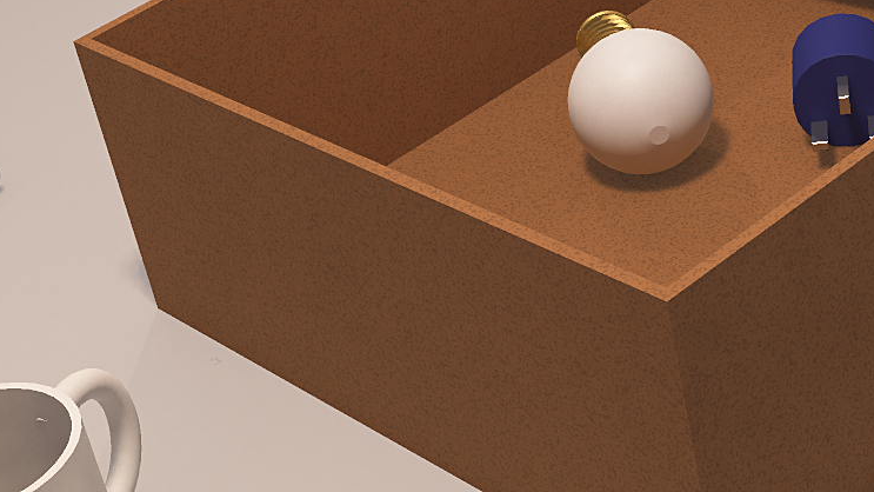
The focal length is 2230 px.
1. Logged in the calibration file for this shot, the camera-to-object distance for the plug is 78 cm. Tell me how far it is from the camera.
78 cm
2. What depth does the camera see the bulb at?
77.5 cm
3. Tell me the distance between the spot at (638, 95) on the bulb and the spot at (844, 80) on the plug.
7.3 cm
